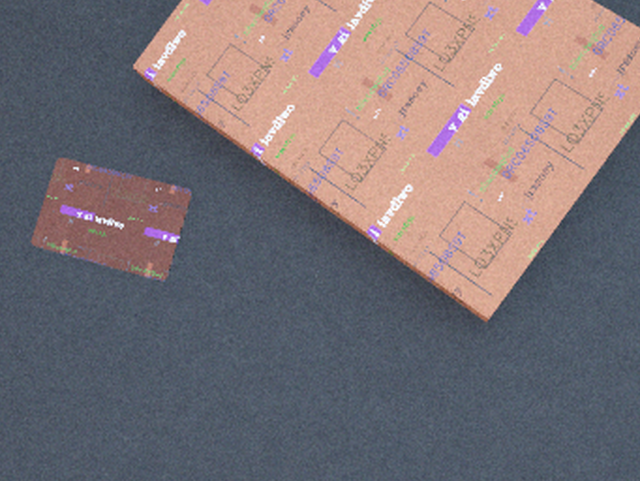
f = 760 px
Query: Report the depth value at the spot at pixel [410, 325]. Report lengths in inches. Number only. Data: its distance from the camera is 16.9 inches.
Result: 16.9
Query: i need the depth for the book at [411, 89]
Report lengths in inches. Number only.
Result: 16.9
